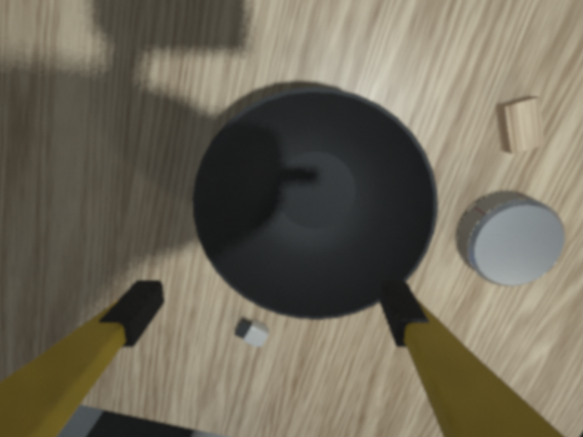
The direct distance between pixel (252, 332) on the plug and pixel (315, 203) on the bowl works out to 15.3 cm.
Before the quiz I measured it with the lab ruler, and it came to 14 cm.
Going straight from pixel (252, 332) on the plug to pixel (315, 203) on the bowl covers 14 cm.
